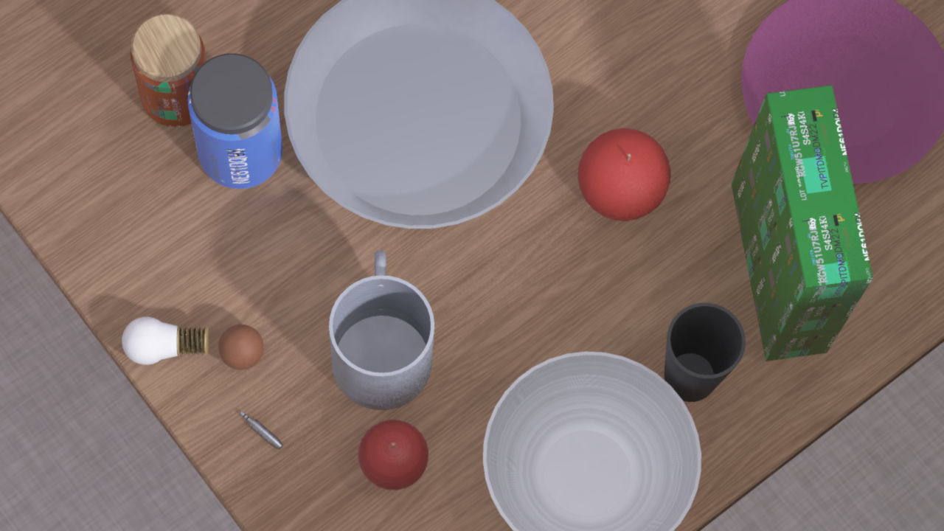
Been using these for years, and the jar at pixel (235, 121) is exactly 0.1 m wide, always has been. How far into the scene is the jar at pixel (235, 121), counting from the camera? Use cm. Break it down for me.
True span = 10.0 cm (as stated)
Edge pixels: (193, 126), (278, 115)
Apparent span = √((278 − 193)² + (126 − 115)²) = 86 px
Focal length ≈ 2450 px
Distance = focal length × true span / apparent span = 2450 × 10.0 / 86 = 284.9 cm
